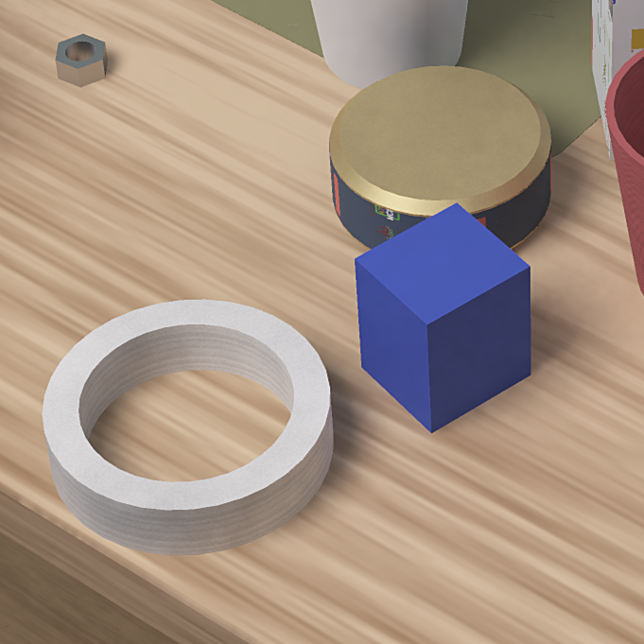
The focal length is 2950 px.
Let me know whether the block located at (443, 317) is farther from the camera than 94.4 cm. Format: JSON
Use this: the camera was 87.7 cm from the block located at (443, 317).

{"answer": false}

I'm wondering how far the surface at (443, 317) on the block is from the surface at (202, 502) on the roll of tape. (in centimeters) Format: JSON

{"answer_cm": 9}

